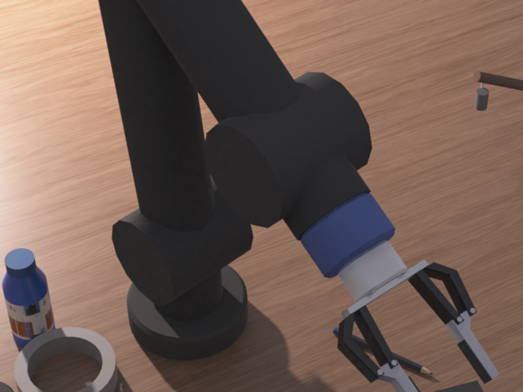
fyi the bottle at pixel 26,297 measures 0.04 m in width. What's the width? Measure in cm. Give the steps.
Real span = 4.0 cm (given)
There's nothing to calculate: the width is 4.0 cm.
